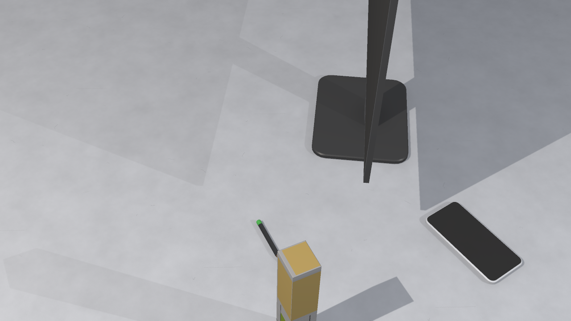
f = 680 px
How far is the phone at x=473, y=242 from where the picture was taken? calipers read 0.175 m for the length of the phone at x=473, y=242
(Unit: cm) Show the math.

Real size = 17.5 cm (your figure)
Endpoints: (439, 209), (508, 274)
Size in pixels = √((508 − 439)² + (274 − 209)²) = 95 px
Depth = focal length × real size ÷ size in pixels = 680 × 17.5 ÷ 95 = 125.3 cm
